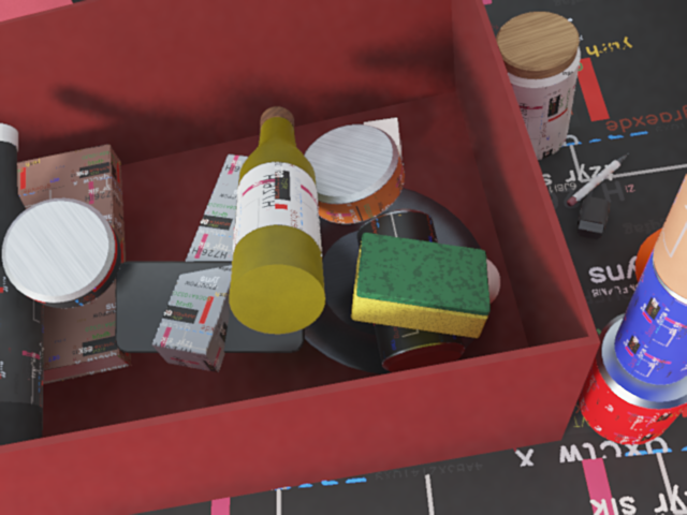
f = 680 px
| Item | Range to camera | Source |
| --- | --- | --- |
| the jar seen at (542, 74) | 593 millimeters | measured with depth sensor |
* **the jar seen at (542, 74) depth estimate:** 593 millimeters.
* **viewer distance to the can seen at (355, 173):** 543 millimeters.
